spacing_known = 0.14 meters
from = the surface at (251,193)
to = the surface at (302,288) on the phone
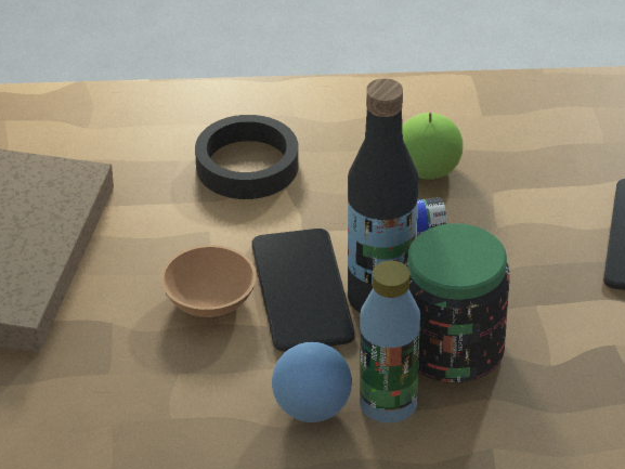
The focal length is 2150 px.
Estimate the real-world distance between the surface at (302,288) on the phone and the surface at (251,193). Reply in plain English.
In the real scene, the surface at (302,288) on the phone and the surface at (251,193) are separated by 0.14 meters, point to point.
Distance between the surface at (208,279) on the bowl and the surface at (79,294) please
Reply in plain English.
The Euclidean distance from the surface at (208,279) on the bowl to the surface at (79,294) measures 0.11 meters.
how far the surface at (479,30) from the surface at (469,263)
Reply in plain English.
The distance from the surface at (479,30) to the surface at (469,263) is 1.65 meters.
